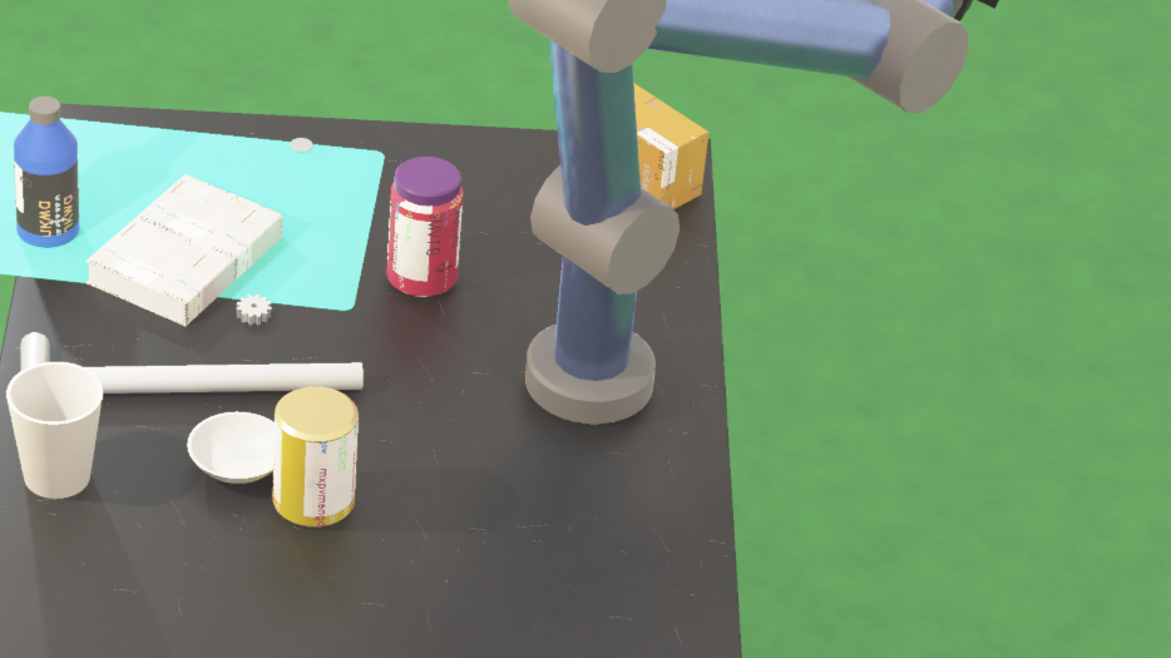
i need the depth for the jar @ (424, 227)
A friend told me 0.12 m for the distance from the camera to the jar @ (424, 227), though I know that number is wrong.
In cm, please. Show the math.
Actual size: about 13.7 cm
Endpoints: (421, 296), (428, 157)
Size in the image = sqrt((428 - 421)^2 + (296 - 157)^2) = 139 px
Focal length: about 3410 px
Distance = focal length * actual size / size in the image = 3410 * 13.7 / 139 = 336.1 cm
